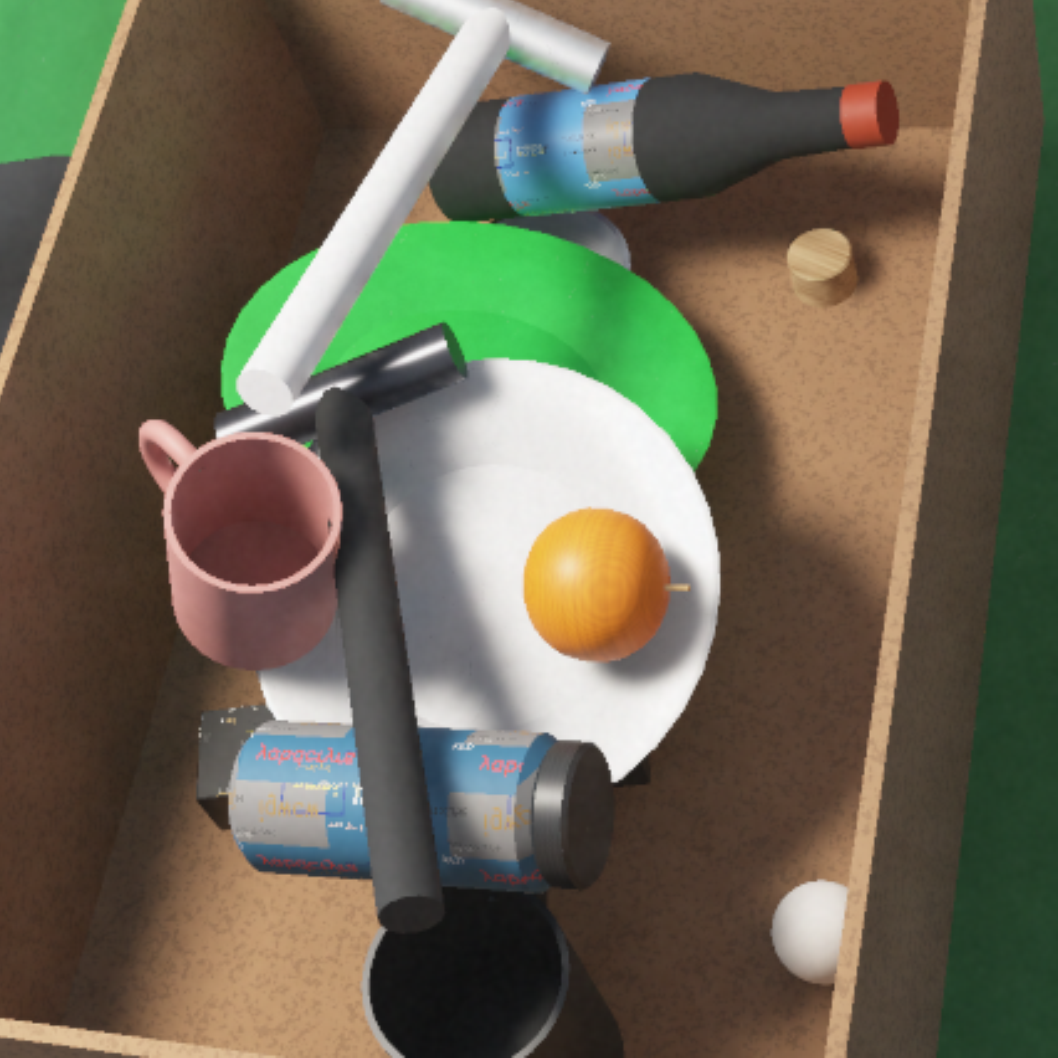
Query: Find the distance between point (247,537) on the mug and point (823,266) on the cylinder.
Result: 332 millimetres
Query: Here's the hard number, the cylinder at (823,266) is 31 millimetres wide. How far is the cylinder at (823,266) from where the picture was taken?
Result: 1190 millimetres
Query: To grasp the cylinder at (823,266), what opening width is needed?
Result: 31 millimetres
